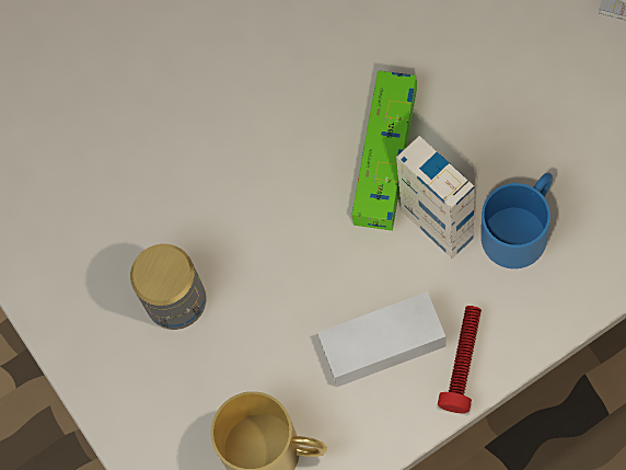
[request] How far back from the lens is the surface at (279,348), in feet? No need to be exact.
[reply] 7 feet
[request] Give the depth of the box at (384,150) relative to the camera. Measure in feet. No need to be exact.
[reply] 7 feet
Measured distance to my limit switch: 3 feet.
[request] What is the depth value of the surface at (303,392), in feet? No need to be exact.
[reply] 7 feet
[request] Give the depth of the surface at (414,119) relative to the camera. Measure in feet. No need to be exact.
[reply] 7 feet
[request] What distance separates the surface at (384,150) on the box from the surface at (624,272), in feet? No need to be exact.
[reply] 1 foot
